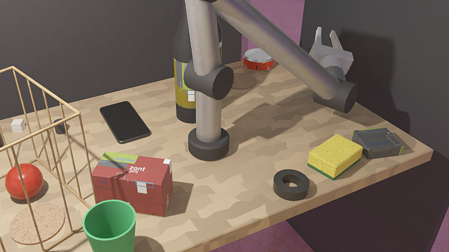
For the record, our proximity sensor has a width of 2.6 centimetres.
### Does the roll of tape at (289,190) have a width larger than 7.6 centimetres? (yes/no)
No

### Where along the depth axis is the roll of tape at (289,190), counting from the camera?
About 72.6 centimetres.

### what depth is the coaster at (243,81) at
I'd say 109.4 centimetres.

